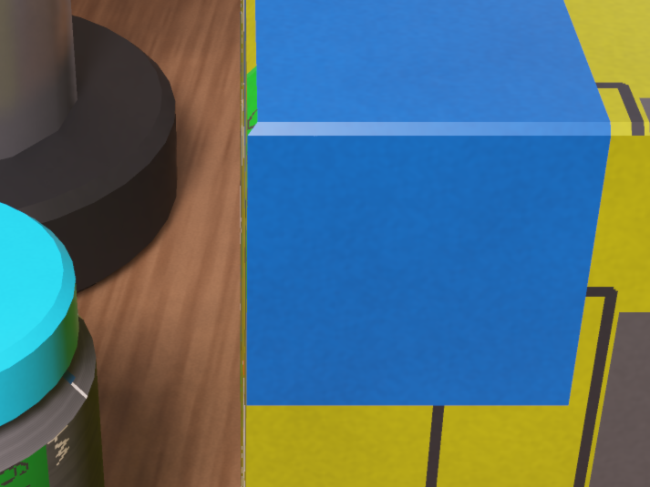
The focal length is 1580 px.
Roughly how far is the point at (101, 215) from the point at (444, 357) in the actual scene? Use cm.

31 centimetres

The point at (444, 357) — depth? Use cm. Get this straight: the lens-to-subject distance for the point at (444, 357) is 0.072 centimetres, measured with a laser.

It looks closer to 13.9 centimetres, so I'd double-check that 0.072 centimetres.

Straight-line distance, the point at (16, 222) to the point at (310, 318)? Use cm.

16.2 centimetres

